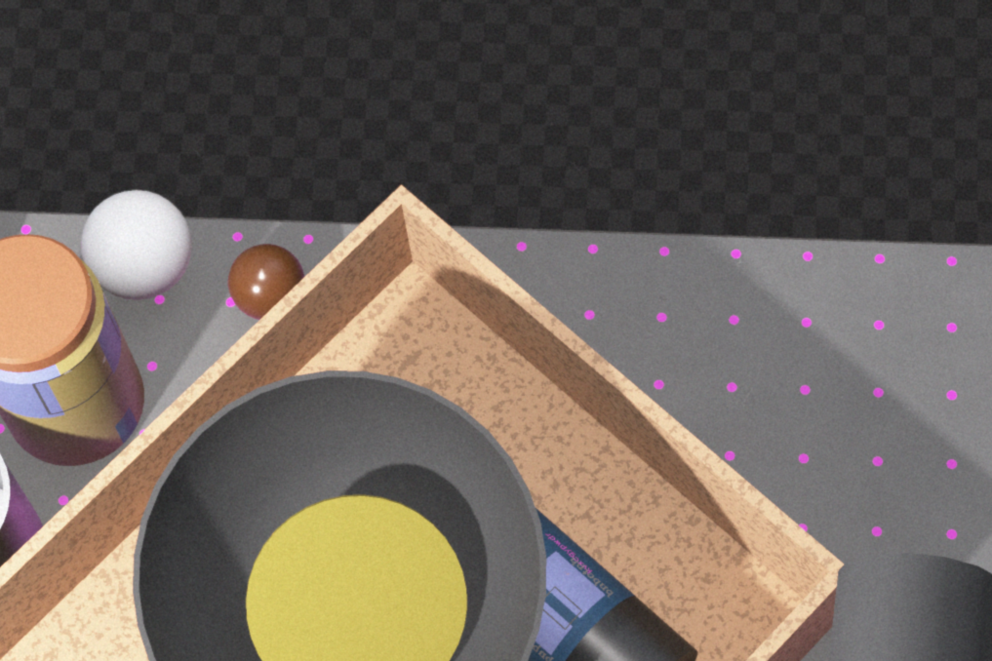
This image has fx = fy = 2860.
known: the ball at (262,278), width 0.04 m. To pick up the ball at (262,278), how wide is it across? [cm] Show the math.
Real size = 4.0 cm, as given
There's nothing to calculate: the width is 4.0 cm.
